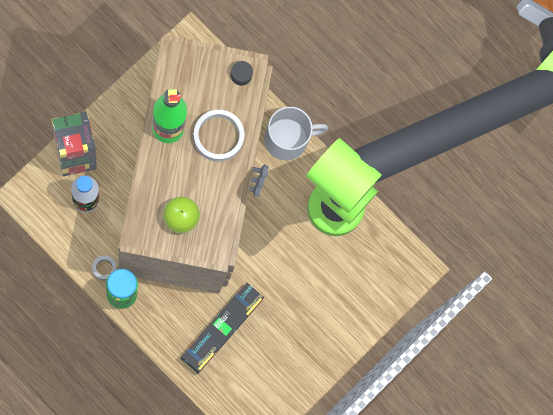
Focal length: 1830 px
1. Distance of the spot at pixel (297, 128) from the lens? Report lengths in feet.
About 12.2 feet
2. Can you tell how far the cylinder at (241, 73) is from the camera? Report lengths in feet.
About 11.2 feet
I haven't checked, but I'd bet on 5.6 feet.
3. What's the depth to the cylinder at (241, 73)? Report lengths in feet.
About 11.2 feet
